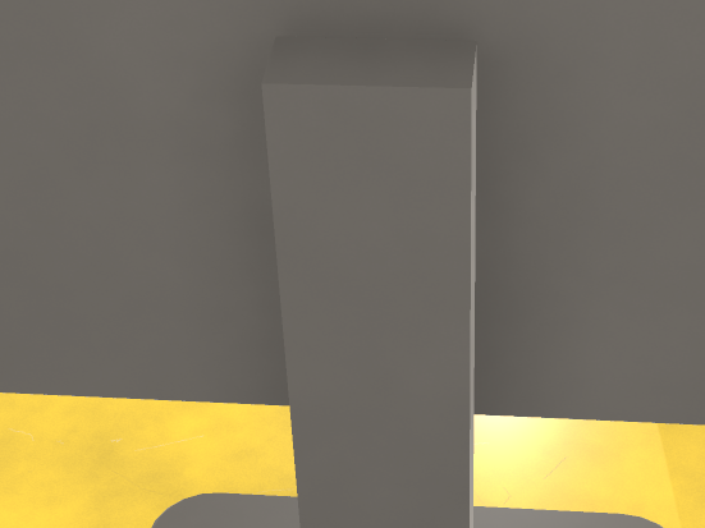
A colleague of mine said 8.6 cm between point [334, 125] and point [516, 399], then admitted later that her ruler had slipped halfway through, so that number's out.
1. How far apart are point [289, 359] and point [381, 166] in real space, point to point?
Approximately 7.6 cm
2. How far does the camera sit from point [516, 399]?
Approximately 51.4 cm
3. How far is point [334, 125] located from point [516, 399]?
Approximately 13.1 cm
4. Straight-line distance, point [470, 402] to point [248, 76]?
Approximately 11.8 cm
